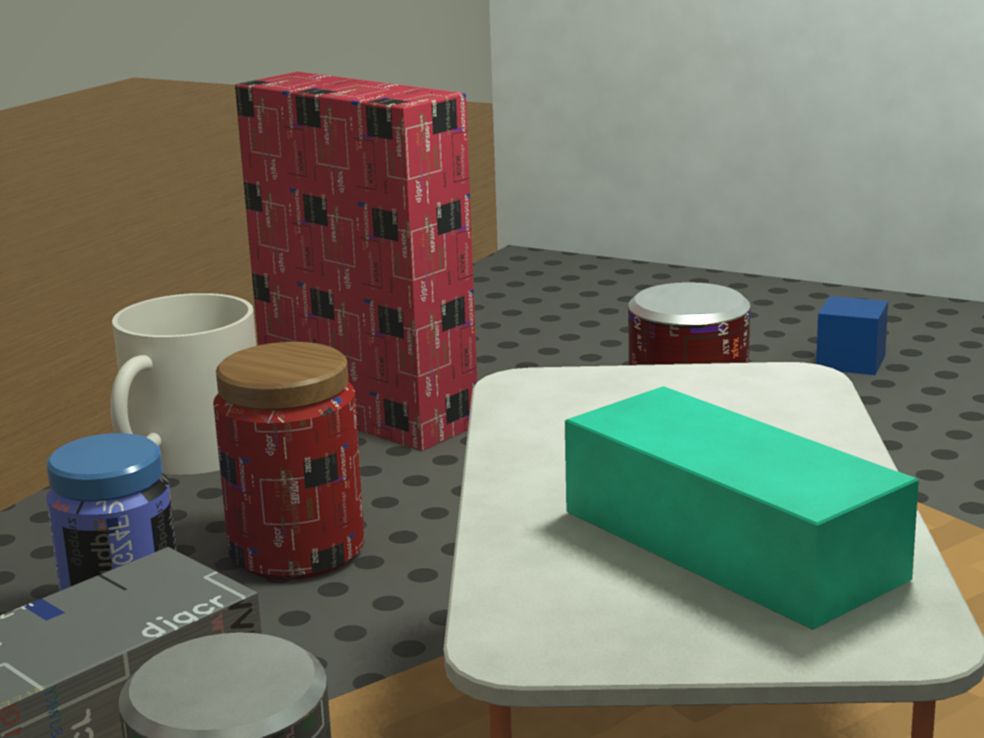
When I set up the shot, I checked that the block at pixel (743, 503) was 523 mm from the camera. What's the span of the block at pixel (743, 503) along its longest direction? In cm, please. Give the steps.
Distance from the camera = 52.3 cm, as given
Endpoints: (565, 444), (912, 571)
Apparent span = √((912 − 565)² + (571 − 444)²) = 370 px
Focal length ≈ 1590 px
Physical span = distance from the camera × apparent span / focal length = 52.3 × 370 / 1590 = 12.2 cm
